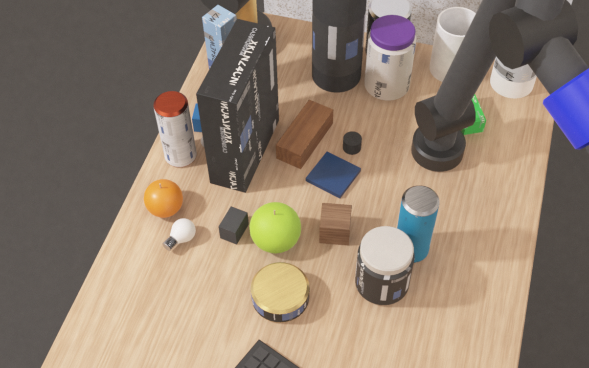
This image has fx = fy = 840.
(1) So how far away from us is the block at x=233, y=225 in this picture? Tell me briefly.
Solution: Somewhere near 127cm.
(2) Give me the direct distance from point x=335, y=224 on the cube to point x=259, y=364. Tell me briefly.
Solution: Looks like 24cm.
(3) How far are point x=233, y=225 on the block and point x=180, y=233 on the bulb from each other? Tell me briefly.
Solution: Somewhere around 8.1cm.
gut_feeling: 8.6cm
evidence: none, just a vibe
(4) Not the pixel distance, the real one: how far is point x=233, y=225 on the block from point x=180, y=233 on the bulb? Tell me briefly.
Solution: Around 8.1cm.
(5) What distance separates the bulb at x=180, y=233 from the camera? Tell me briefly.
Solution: Approximately 126.6cm.
